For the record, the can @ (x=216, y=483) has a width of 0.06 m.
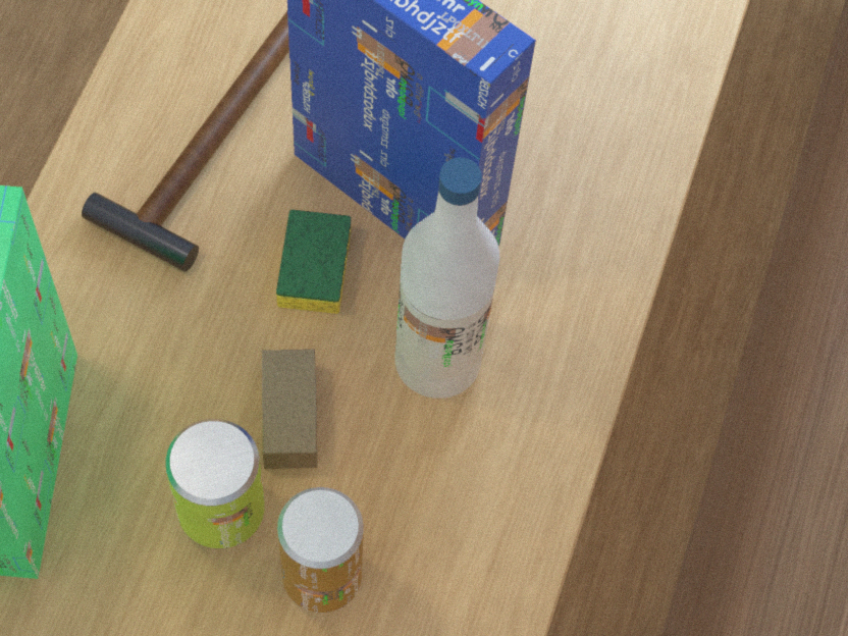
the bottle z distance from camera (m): 1.06
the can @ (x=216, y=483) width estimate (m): 0.06
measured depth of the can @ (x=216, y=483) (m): 1.08
